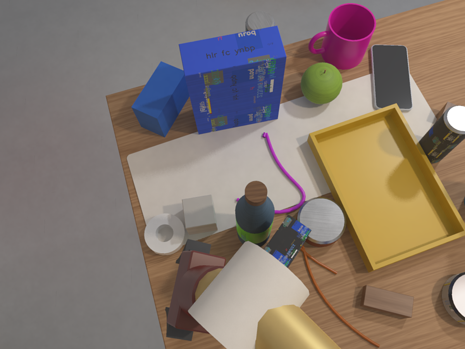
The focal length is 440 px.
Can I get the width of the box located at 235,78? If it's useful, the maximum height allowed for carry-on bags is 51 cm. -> Around 15.9 cm.
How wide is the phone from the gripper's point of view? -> Around 7.6 cm.
